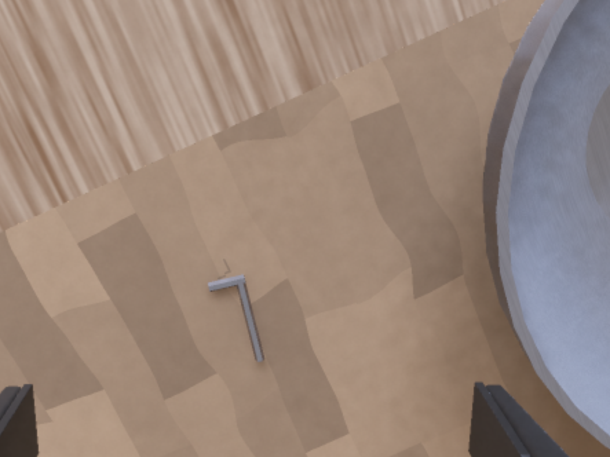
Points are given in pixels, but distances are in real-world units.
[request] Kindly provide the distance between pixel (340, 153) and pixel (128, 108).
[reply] 7 cm.
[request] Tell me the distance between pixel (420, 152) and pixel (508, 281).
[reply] 7.5 cm.
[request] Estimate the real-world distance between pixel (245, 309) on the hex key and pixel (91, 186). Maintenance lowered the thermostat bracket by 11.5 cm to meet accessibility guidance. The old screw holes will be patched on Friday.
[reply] 6.6 cm.
